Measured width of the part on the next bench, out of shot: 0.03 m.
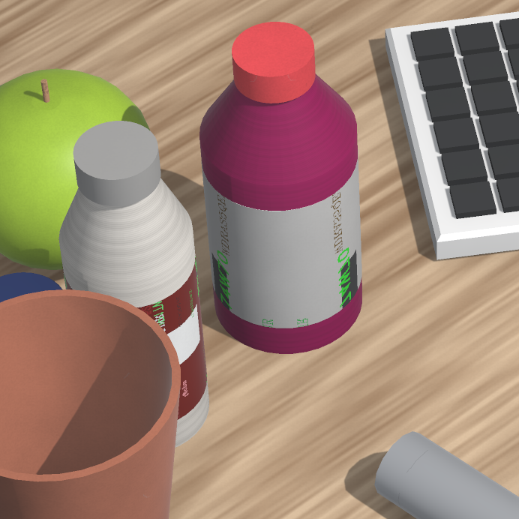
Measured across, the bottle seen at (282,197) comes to 0.058 m.
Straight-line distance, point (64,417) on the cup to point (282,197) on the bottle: 0.114 m.
